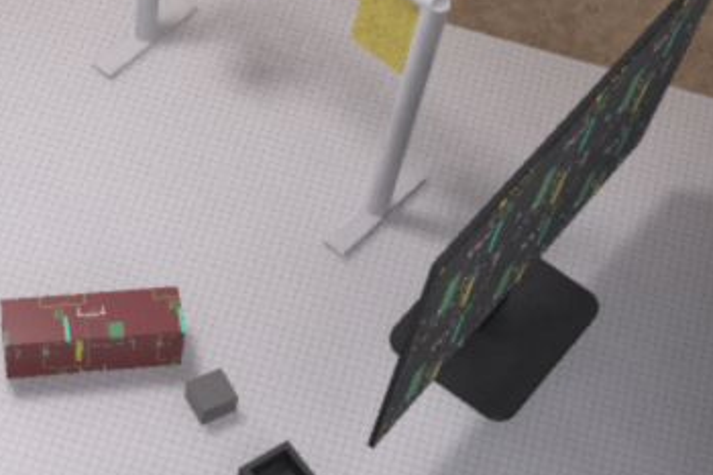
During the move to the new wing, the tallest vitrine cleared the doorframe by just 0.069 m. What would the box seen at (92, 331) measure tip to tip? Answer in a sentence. Along its longest axis, the box seen at (92, 331) measures 0.19 m.
